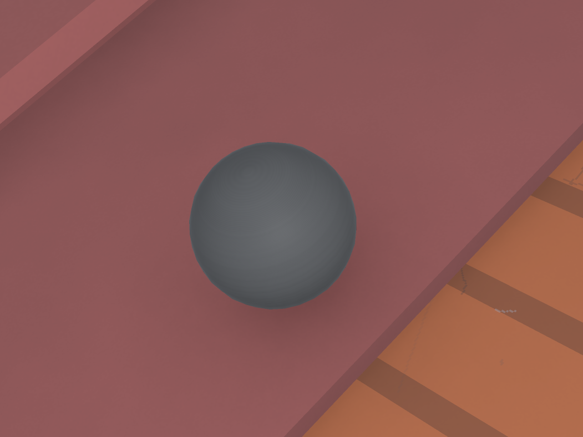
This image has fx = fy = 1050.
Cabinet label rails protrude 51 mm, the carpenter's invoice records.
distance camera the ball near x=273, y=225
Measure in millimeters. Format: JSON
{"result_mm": 255}
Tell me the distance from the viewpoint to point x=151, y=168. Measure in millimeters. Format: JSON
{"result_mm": 336}
